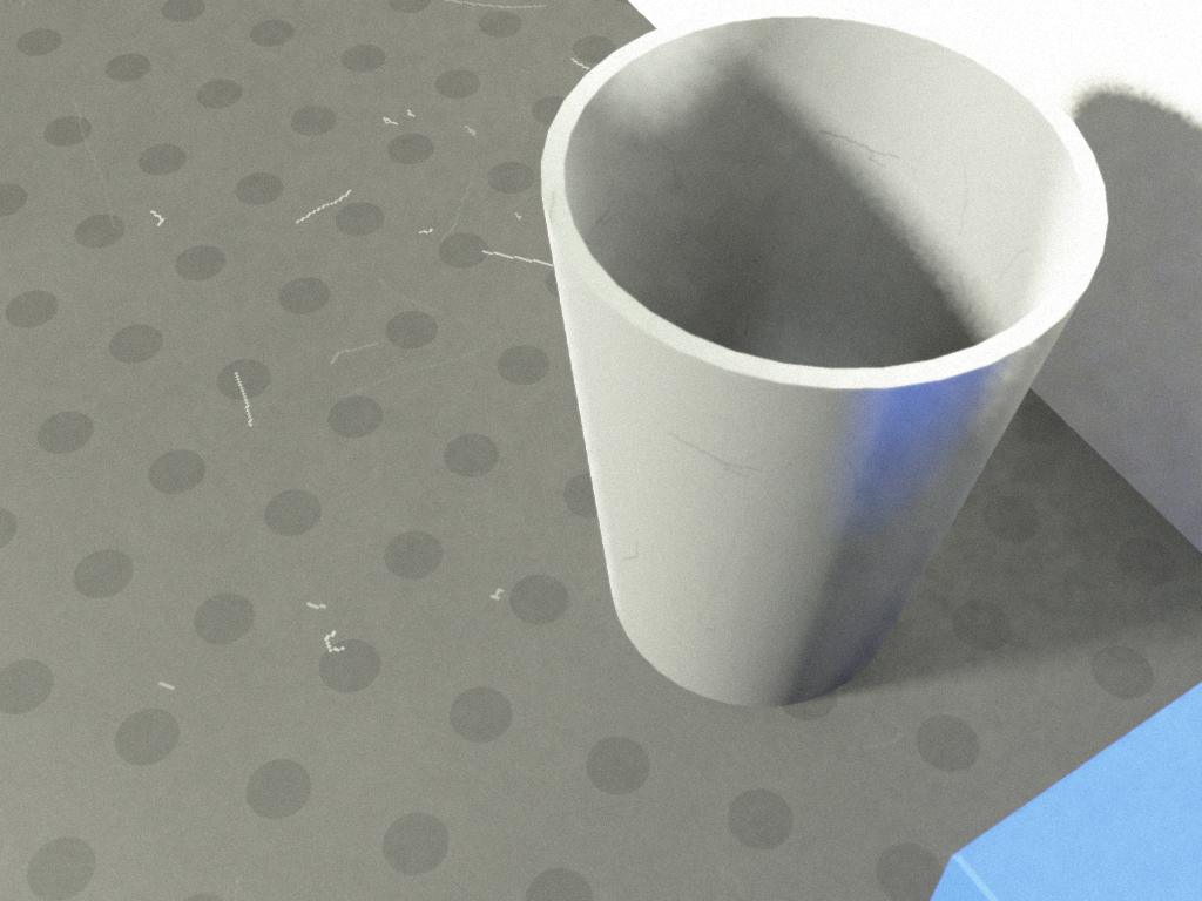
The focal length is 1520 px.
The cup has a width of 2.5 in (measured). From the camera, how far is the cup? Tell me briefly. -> That's 9 in.
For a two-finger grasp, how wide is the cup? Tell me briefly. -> 2.5 in, as you mentioned.
